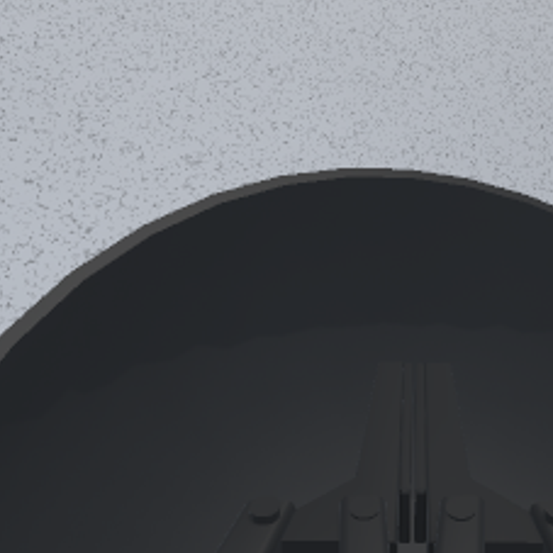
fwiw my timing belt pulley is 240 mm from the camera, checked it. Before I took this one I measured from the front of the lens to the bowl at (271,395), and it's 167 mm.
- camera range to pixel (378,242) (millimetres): 165
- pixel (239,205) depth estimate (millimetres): 144
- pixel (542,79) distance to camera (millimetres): 280
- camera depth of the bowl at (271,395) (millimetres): 167
